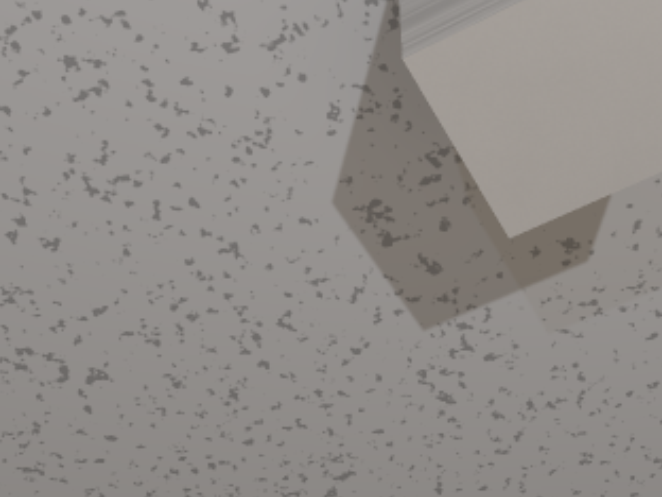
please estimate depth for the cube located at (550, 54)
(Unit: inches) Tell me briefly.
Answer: The cube located at (550, 54) sits 6.7 inches from the camera.
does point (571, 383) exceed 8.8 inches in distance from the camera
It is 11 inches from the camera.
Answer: Yes
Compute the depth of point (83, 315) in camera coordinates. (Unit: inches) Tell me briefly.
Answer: Point (83, 315) has a depth from the camera of 10.6 inches.
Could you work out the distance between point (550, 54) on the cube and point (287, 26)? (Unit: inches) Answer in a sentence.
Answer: A straight line from point (550, 54) on the cube to point (287, 26) would be 2.7 inches long.
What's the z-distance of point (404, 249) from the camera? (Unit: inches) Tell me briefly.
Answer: Point (404, 249) has a depth from the camera of 9.9 inches.
